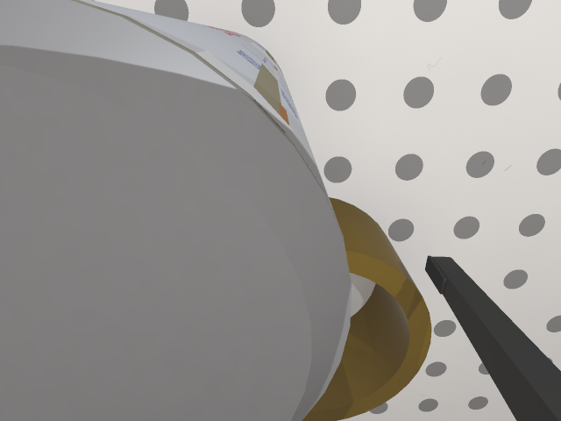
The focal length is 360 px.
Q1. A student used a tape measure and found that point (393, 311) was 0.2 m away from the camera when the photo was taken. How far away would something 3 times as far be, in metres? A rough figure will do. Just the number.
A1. 0.6

